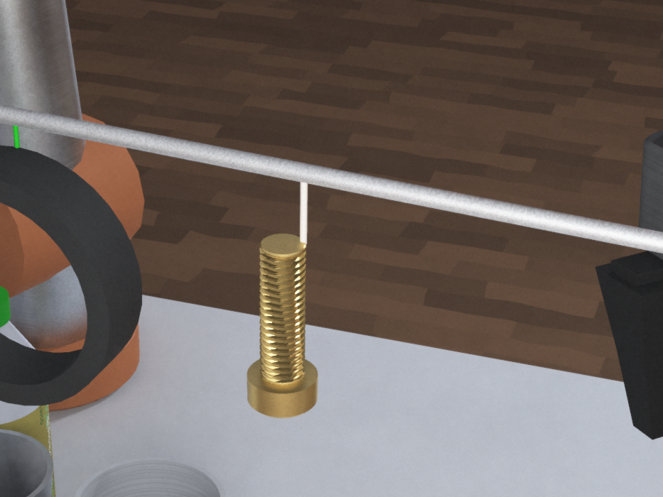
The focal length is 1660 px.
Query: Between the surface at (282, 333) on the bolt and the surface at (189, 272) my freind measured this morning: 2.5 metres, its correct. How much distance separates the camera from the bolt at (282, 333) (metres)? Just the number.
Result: 0.728
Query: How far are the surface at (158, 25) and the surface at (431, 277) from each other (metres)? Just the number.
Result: 1.46
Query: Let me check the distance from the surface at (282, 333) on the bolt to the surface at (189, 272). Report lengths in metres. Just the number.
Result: 2.5
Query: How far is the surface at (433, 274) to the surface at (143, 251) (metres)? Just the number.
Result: 0.578
